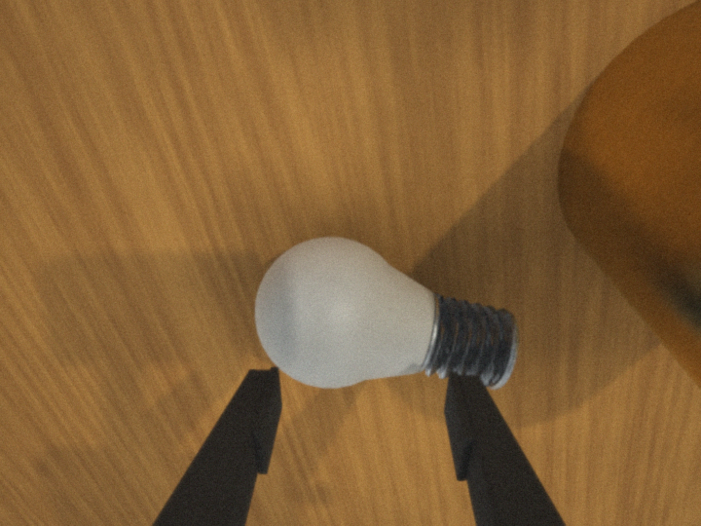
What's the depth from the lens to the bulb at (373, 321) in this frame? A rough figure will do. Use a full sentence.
Measured from the camera, the bulb at (373, 321) is 12 centimetres away.
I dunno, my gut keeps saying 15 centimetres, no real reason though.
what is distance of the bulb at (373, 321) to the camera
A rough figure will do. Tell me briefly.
The depth at the bulb at (373, 321) is 12 centimetres.
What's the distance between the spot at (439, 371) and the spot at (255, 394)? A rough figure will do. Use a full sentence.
The direct distance between the spot at (439, 371) and the spot at (255, 394) works out to 6 centimetres.
